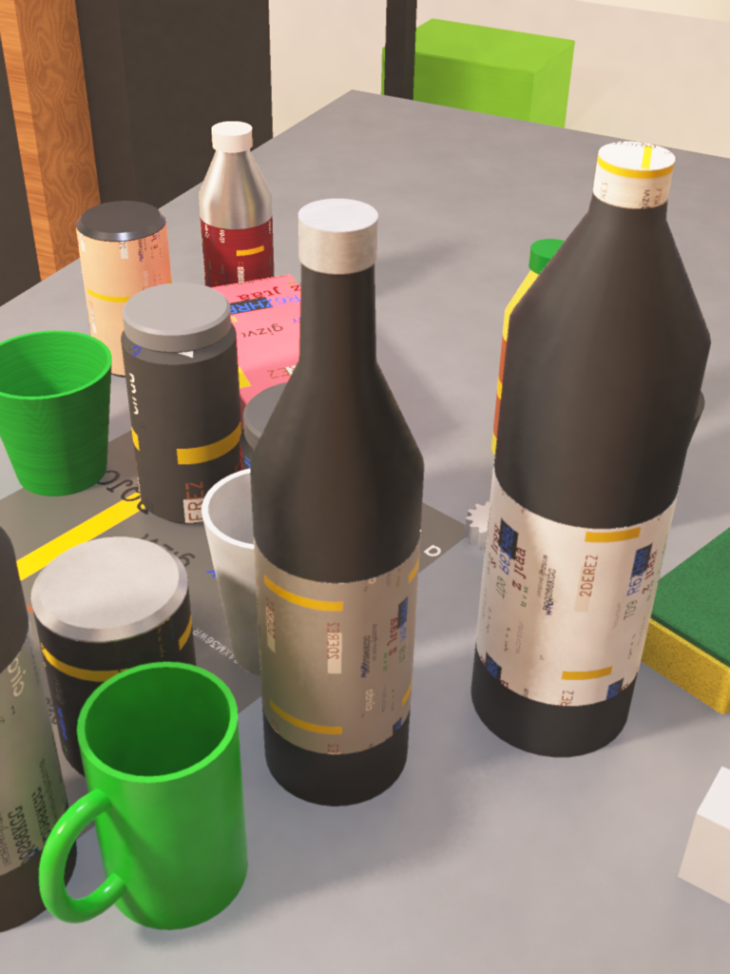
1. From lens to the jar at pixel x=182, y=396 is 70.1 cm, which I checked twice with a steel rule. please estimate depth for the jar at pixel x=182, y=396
70.1 cm
